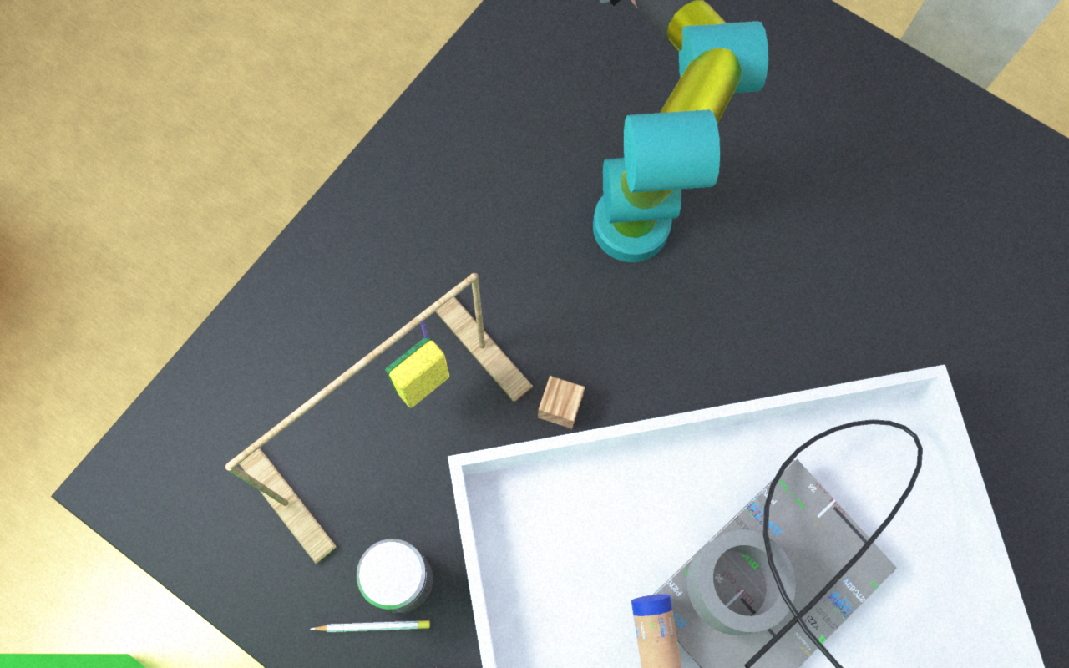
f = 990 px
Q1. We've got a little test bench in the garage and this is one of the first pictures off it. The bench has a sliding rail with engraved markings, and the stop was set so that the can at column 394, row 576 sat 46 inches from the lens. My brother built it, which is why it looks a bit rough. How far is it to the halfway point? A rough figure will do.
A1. It works out to 23 inches.

